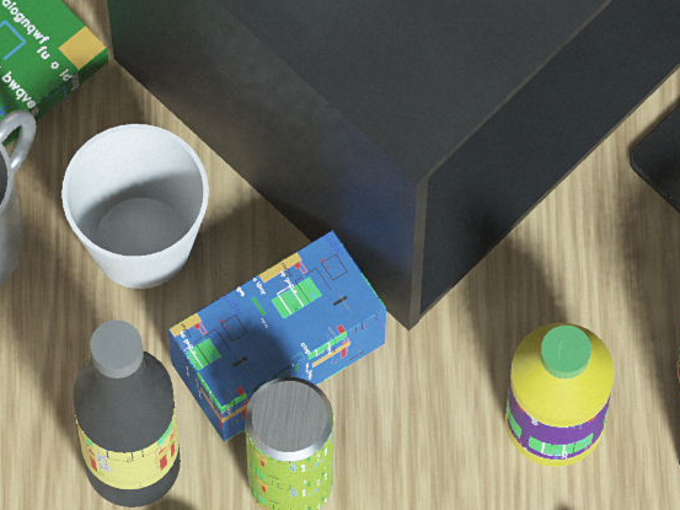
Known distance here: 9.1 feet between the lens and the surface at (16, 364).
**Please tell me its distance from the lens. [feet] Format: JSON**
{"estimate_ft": 9.1}

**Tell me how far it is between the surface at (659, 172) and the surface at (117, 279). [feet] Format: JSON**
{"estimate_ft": 1.2}

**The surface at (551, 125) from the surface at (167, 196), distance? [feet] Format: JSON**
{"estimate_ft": 0.8}

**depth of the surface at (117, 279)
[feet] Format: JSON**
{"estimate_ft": 9.1}

